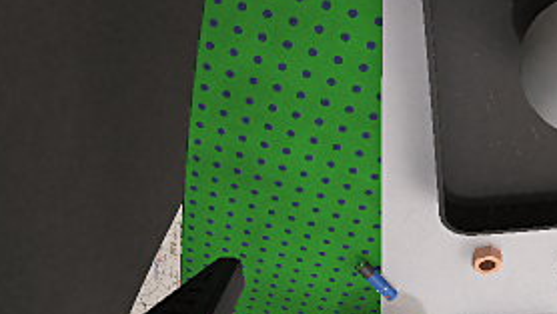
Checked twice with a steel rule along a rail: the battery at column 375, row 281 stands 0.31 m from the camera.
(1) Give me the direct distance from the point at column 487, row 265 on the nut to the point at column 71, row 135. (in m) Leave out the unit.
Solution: 0.342
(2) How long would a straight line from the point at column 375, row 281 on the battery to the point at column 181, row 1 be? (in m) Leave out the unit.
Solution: 0.416
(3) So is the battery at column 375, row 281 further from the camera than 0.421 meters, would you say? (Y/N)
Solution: N.
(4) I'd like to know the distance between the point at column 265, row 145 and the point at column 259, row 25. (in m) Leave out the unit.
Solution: 0.07
